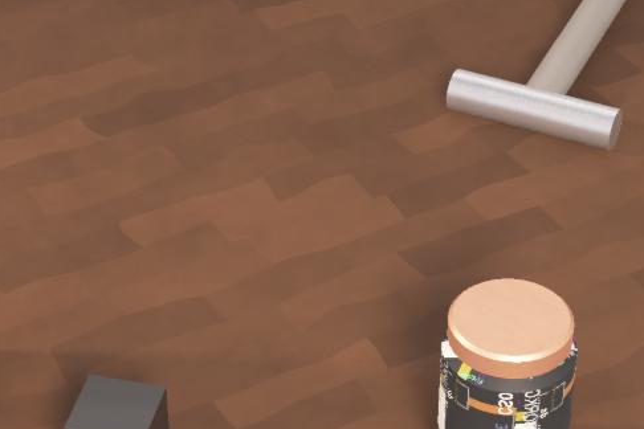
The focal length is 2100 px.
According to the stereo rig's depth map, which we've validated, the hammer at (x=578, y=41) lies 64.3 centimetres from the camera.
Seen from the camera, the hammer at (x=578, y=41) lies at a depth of 64.3 centimetres.
